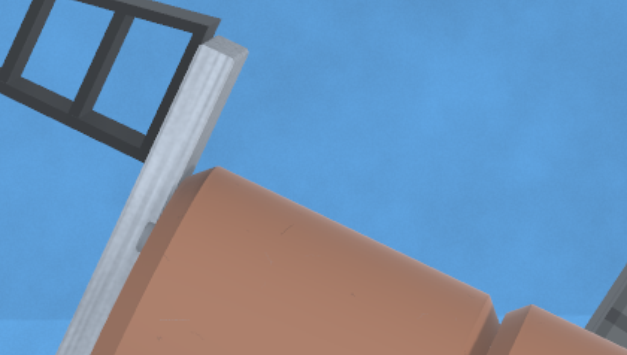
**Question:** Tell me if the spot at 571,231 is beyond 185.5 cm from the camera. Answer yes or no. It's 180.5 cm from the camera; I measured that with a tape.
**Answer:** No

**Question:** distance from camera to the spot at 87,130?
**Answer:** ~72.7 cm

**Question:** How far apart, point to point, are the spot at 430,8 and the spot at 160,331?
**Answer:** ~110 cm

